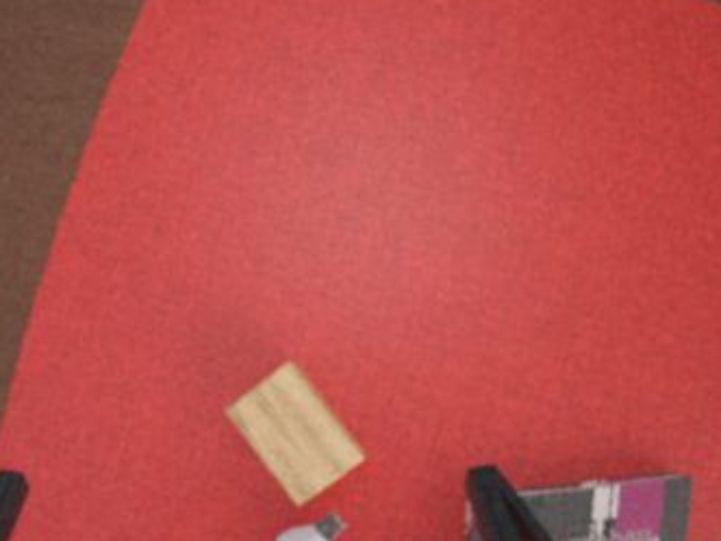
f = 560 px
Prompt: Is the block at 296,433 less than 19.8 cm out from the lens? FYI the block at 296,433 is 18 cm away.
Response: yes

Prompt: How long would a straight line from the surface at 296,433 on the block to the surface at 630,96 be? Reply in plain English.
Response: Straight-line distance, the surface at 296,433 on the block to the surface at 630,96: 20.1 cm.

